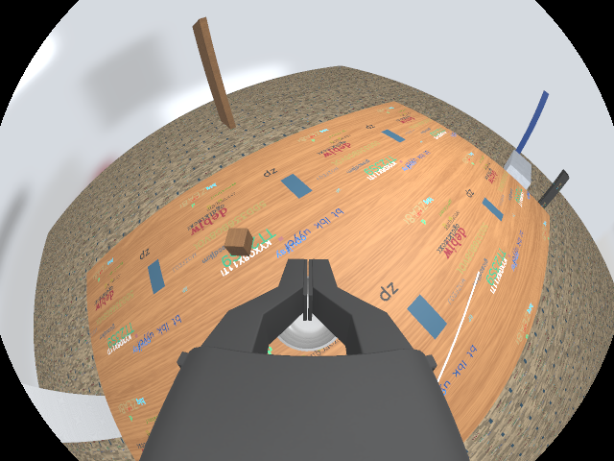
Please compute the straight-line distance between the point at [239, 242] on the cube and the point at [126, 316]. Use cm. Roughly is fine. About 28 centimeters.
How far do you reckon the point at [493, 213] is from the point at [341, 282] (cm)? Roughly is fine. About 38 centimeters.
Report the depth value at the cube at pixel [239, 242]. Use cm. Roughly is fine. About 28 centimeters.
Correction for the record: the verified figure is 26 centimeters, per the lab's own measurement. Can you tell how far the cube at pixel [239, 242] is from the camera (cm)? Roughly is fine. 26 centimeters.
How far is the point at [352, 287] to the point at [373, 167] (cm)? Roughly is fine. About 24 centimeters.
